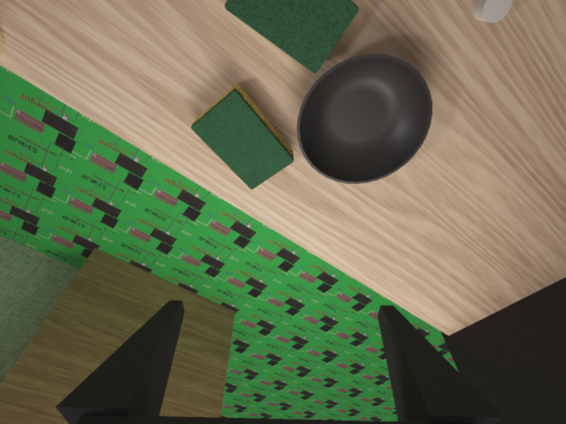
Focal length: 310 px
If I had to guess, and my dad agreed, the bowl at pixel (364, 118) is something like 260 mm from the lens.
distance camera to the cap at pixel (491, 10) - 272 mm
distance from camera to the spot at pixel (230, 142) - 341 mm
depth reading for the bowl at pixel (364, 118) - 346 mm
